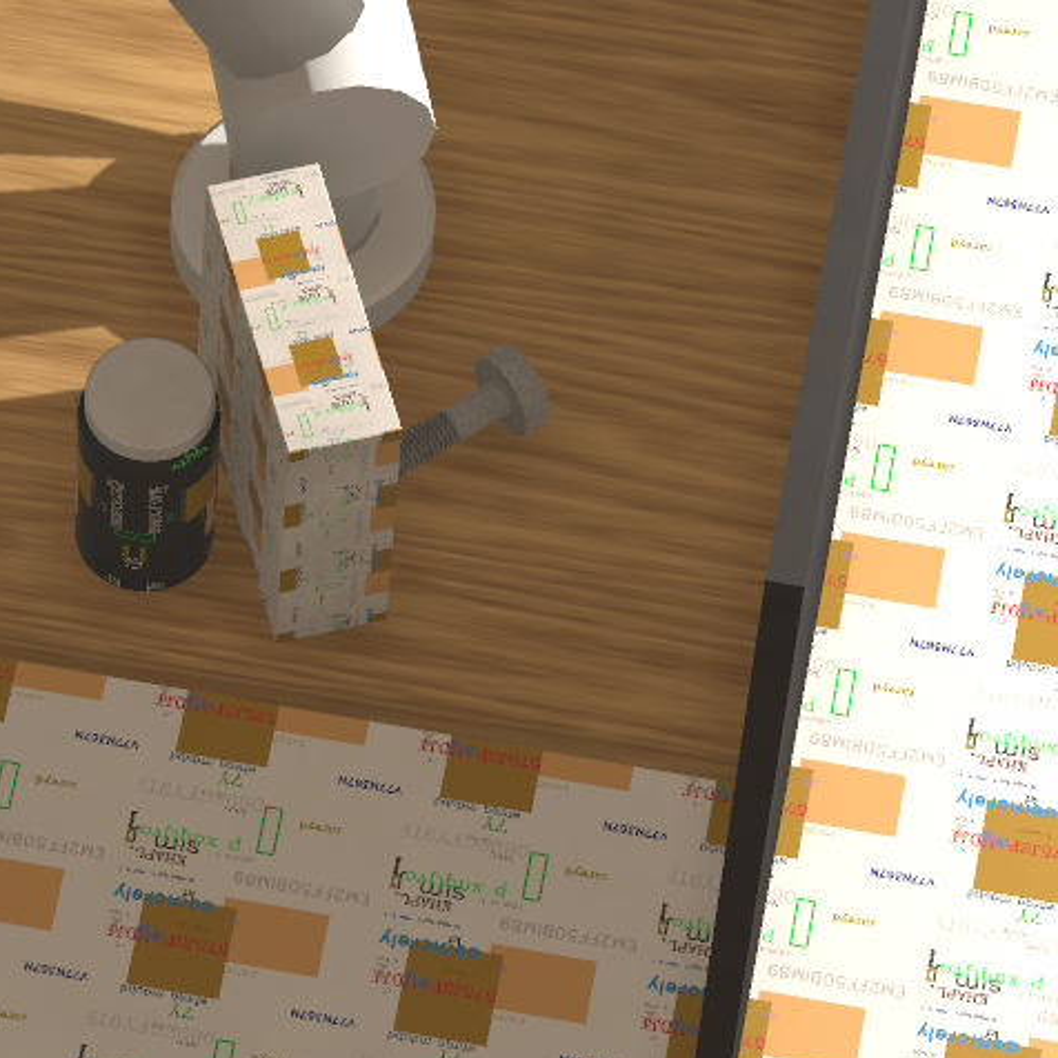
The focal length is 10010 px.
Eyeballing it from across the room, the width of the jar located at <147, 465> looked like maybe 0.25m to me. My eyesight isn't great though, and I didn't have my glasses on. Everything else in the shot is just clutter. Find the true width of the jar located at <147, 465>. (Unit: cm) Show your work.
Depth ≈ 514.3 cm
Opposite edges: (79, 462), (216, 467)
Apparent size = √((216 - 79)² + (467 - 462)²) = 137 px
True size = depth × apparent size / focal length = 514.3 × 137 / 10010 = 7.0 cm
